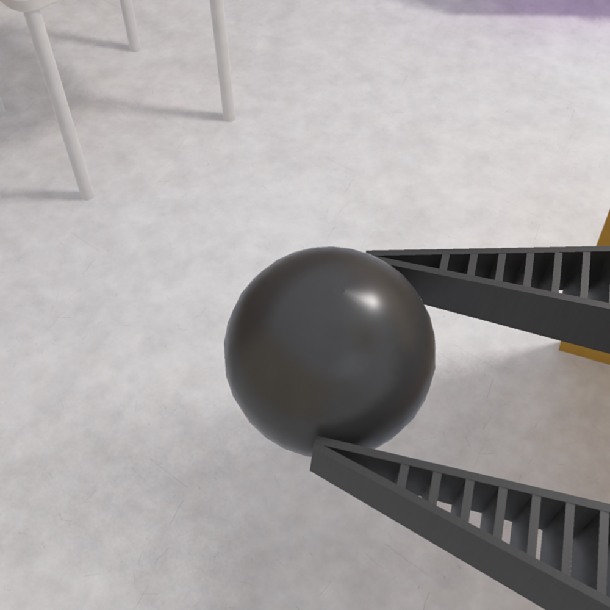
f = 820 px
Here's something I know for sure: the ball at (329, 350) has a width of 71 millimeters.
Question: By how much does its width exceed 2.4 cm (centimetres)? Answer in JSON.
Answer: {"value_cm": 4.7}

